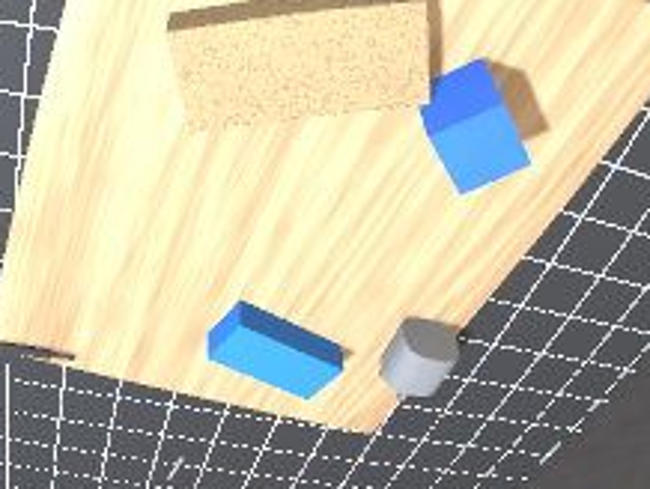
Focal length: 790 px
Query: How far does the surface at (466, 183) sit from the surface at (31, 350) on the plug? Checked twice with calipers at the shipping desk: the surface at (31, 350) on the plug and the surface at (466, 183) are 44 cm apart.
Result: It comes to 44 cm.
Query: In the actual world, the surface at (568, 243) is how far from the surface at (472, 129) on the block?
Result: It comes to 21.4 cm.
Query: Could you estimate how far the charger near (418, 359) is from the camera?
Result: That's 69.5 cm.
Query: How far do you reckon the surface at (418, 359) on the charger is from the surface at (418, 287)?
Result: I get 6.4 cm.
